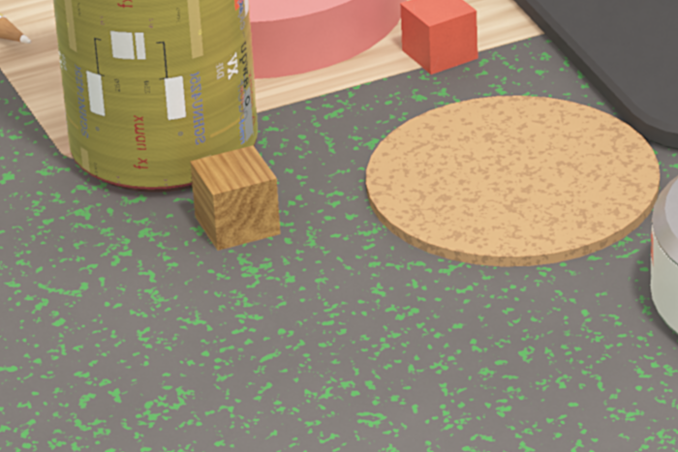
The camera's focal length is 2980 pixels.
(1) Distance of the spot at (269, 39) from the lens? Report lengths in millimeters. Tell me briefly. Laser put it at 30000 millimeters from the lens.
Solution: I think there's been a mix-up: it looks like 1073 millimeters, not 30000 millimeters.
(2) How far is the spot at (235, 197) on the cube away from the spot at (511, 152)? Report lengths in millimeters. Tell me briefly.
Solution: 104 millimeters or so.
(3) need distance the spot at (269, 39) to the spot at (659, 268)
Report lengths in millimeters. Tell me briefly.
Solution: roughly 203 millimeters
